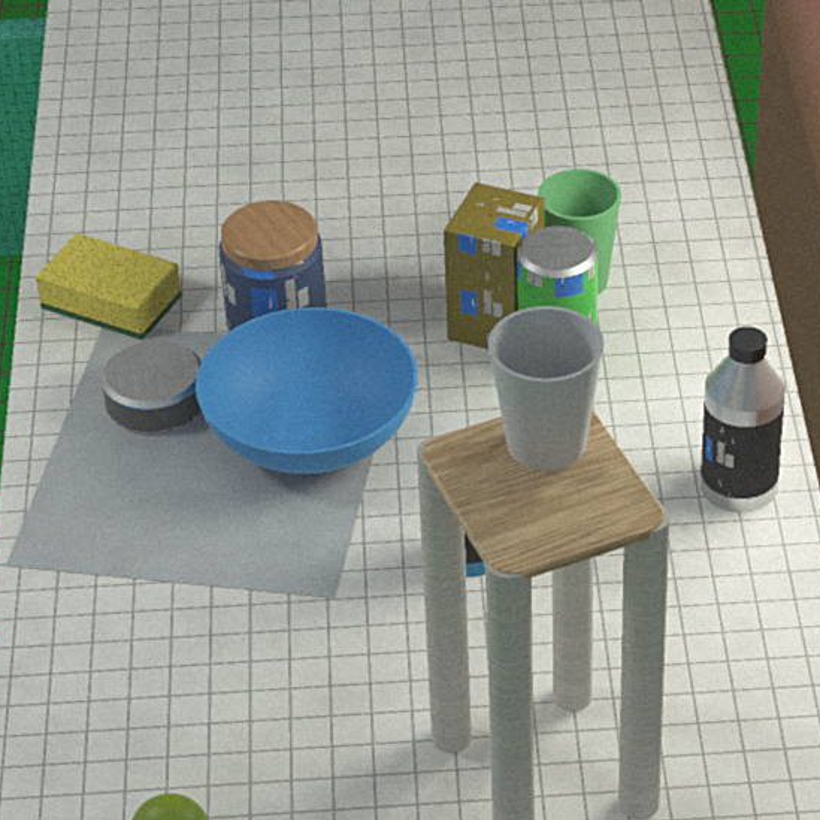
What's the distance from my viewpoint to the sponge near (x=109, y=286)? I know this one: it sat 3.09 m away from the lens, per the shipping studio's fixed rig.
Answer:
3.09 m.
